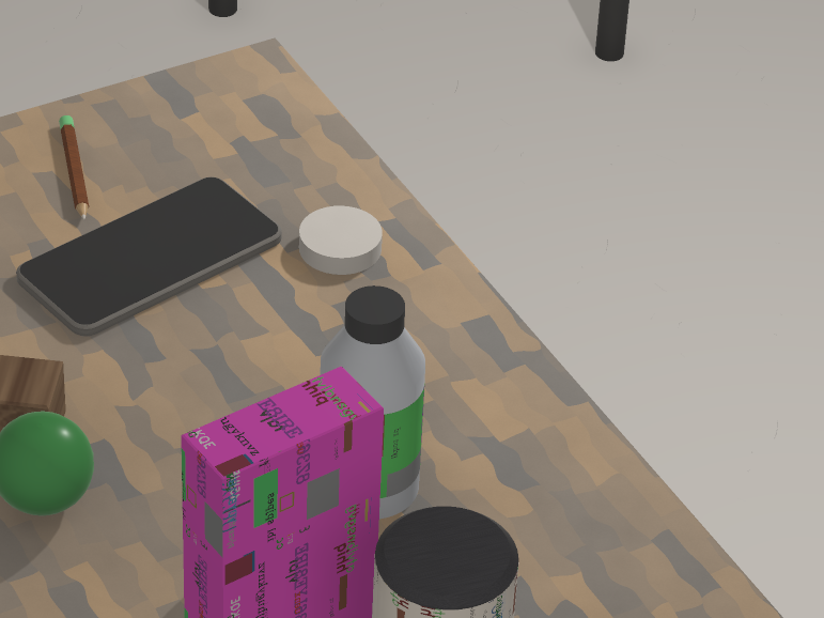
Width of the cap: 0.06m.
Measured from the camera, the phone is 2.21m away.
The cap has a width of 0.06m.
